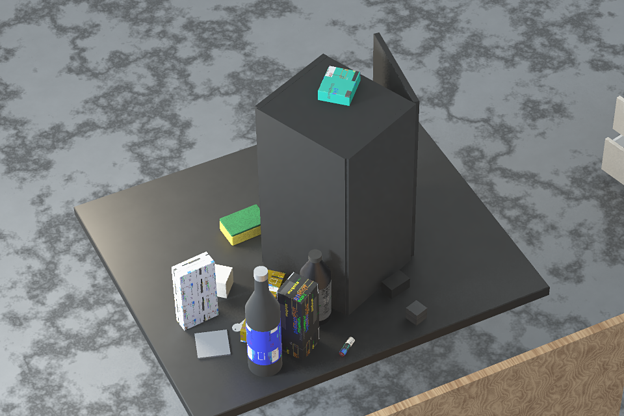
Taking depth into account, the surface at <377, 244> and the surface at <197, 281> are 41 cm apart.
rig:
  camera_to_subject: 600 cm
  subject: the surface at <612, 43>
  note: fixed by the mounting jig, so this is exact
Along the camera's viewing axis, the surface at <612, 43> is 600 cm out.
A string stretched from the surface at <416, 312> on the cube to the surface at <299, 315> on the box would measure 31 cm.
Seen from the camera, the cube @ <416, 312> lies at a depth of 425 cm.
